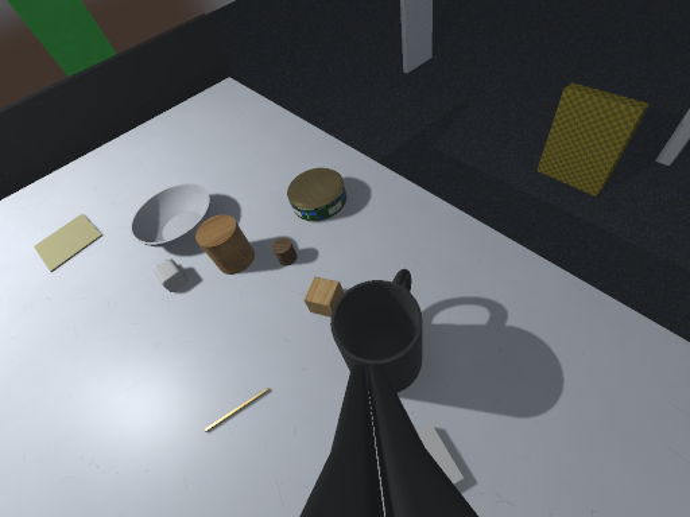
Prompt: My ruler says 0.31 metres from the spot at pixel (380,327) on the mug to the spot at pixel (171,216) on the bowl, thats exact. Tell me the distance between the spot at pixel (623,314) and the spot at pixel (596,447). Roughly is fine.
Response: ~0.11 metres

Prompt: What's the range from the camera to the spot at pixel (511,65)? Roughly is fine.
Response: ~1.79 metres

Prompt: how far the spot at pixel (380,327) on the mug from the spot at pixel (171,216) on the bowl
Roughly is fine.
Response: 0.31 metres

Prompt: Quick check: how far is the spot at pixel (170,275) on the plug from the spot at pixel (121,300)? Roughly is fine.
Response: ~0.07 metres

